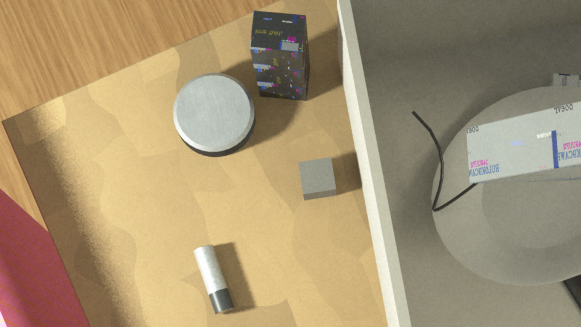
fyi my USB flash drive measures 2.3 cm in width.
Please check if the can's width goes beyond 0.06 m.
Yes.
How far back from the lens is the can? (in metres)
Approx. 1.63 m.
